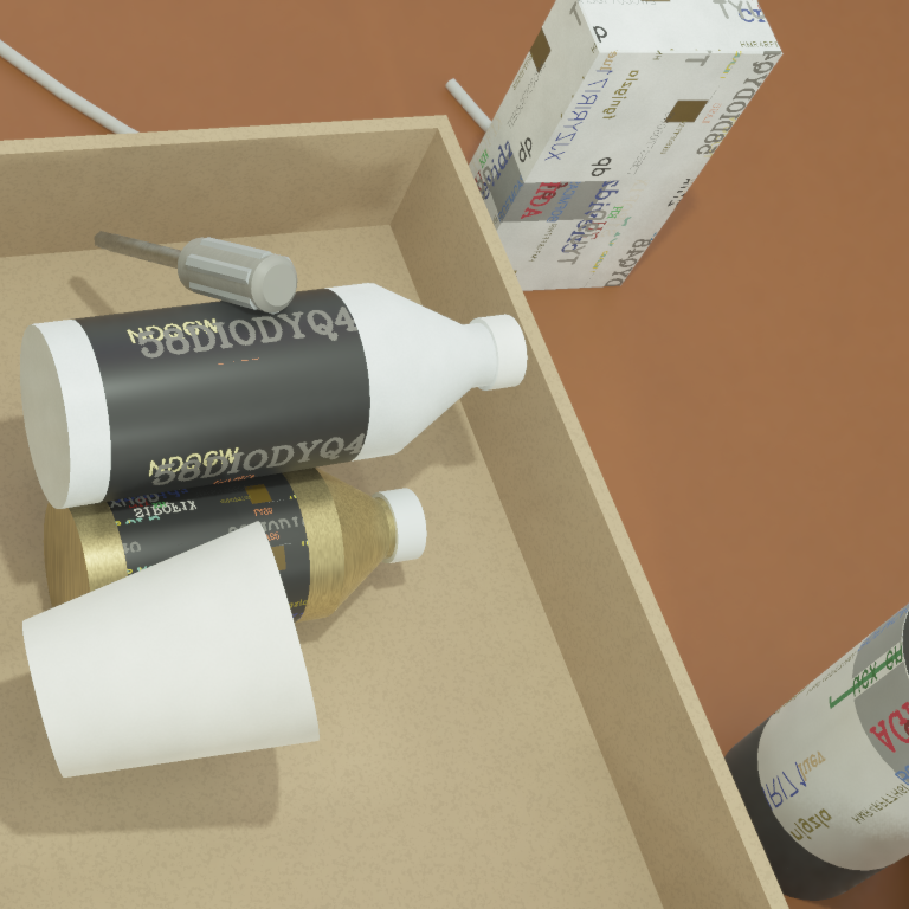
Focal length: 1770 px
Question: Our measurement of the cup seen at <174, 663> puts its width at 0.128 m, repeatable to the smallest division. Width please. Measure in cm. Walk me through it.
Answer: True size = 12.8 cm (from the question)
No estimate is needed, so the answer is 12.8 cm.
